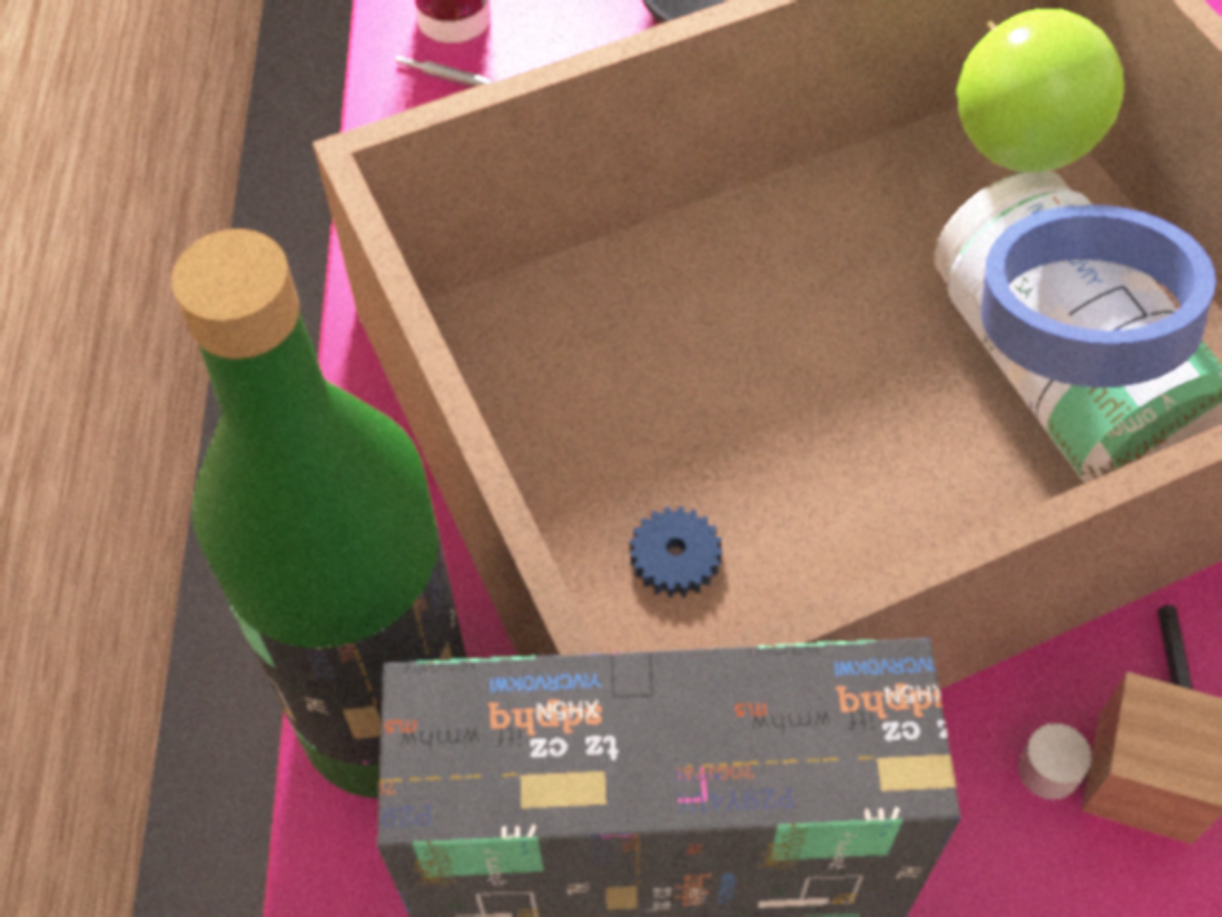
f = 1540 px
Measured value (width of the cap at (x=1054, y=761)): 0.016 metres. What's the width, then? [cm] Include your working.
True span = 1.6 cm (your figure)
So the width is 1.6 cm.
